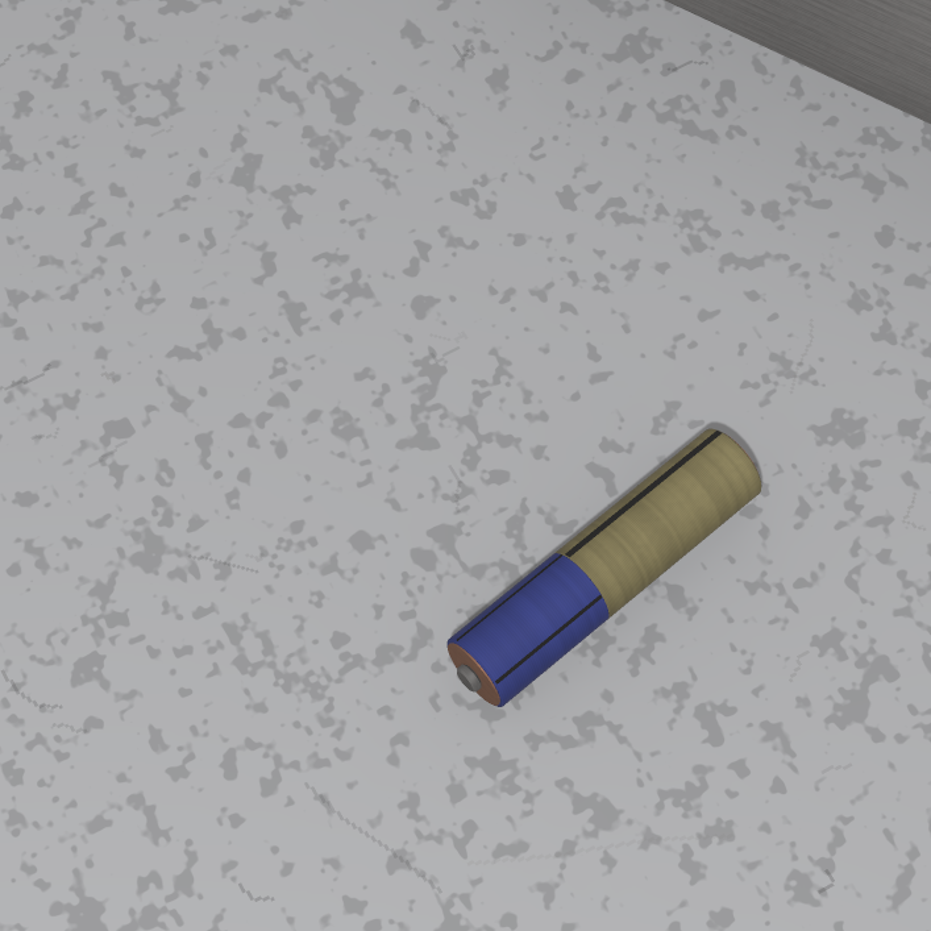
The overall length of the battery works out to 4.6 centimetres.
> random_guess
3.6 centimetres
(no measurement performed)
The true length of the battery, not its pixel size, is 4.6 centimetres.
